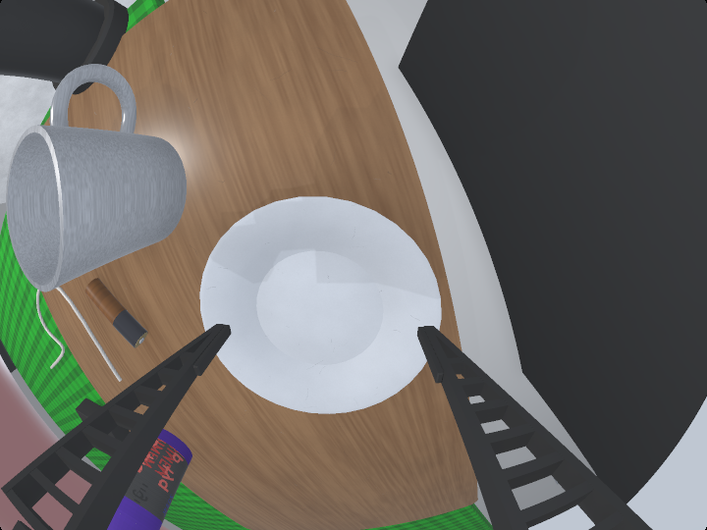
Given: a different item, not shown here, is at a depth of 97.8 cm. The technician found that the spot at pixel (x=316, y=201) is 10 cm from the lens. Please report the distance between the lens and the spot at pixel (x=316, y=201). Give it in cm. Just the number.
10
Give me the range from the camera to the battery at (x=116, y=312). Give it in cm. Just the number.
12.1
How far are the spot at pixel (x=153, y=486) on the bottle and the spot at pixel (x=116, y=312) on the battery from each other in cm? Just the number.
13.7
